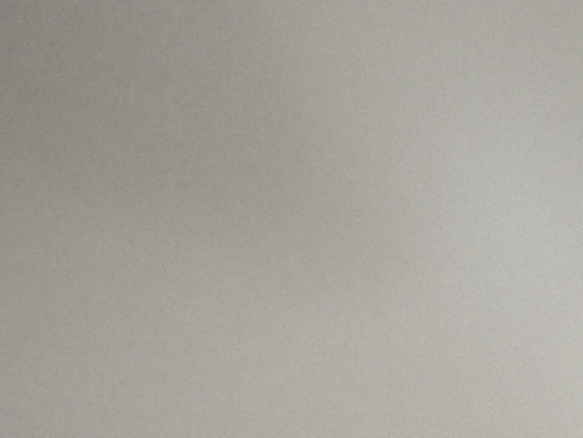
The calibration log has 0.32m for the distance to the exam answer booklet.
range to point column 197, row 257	0.118m.
